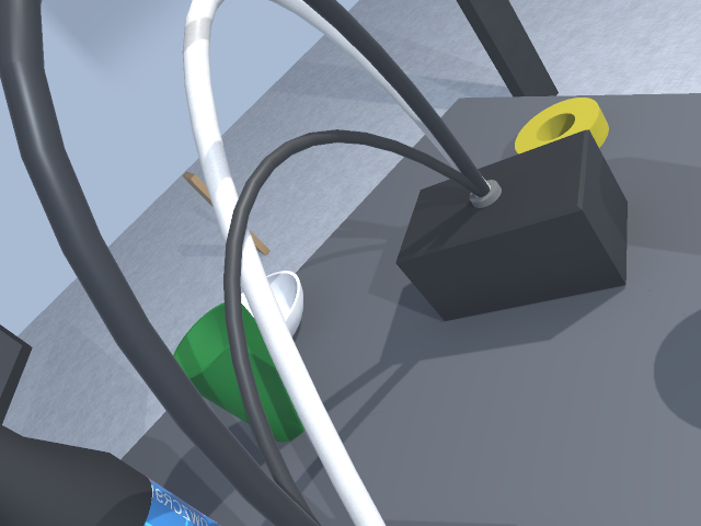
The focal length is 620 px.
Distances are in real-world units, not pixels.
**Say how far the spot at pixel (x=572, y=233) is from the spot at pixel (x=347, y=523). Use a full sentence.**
A string stretched from the spot at pixel (x=572, y=233) to the spot at pixel (x=347, y=523) would measure 21.3 cm.

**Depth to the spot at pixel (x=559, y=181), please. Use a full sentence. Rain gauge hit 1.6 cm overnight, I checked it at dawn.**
The z-distance from the camera to the spot at pixel (x=559, y=181) is 35.6 cm.

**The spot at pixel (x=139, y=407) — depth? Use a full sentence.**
Measured from the camera, the spot at pixel (x=139, y=407) is 249.6 cm away.

